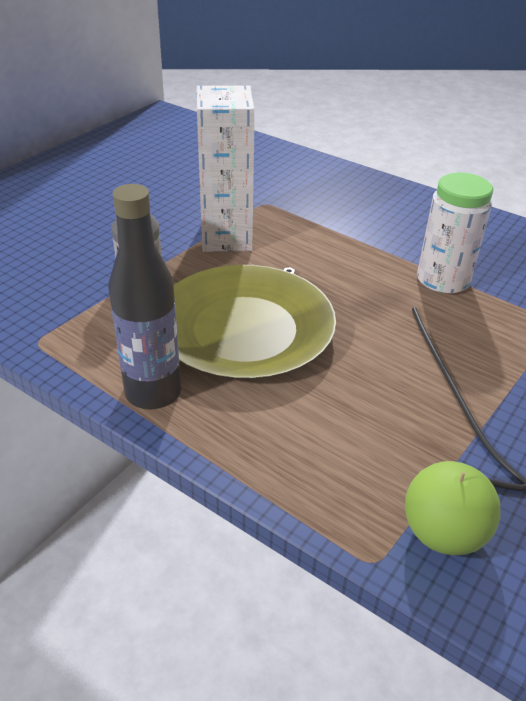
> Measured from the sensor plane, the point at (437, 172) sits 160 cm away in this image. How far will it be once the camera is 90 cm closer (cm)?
70 cm
